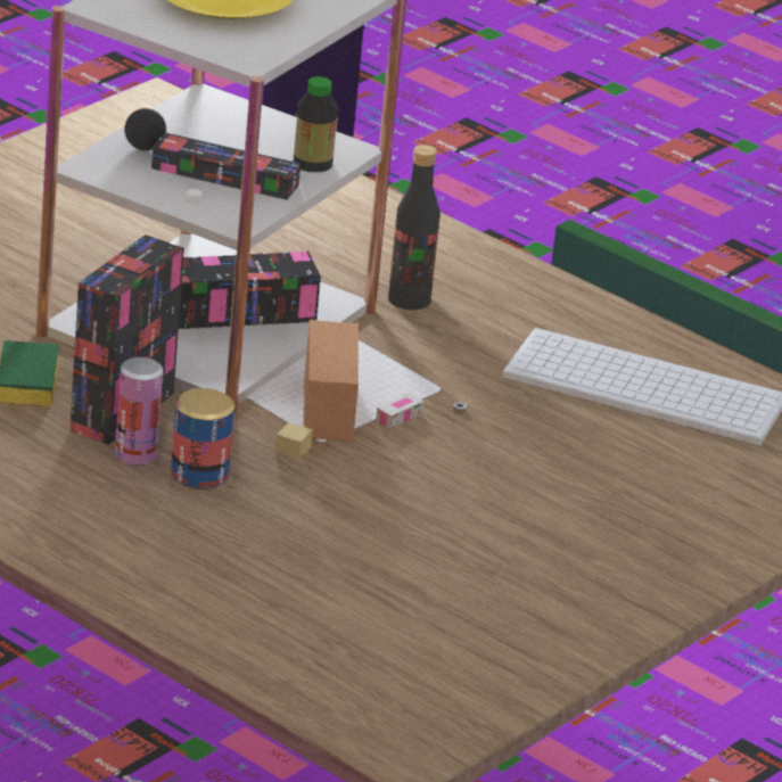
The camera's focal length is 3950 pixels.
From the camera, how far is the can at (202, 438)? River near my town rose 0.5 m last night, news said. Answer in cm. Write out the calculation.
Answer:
Physical size ≈ 7.4 cm
Edges: (173, 436), (232, 441)
Size in the image = √((232 - 173)² + (441 - 436)²) = 59 px
Depth = focal length × physical size / size in the image = 3950 × 7.4 / 59 = 495.4 cm
